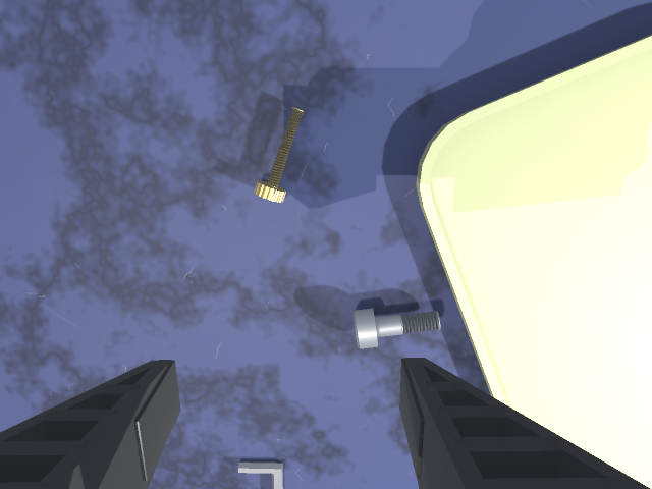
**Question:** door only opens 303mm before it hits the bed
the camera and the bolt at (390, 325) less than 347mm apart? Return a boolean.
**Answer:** true

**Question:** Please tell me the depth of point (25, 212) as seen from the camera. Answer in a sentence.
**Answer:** I'd estimate 225mm.

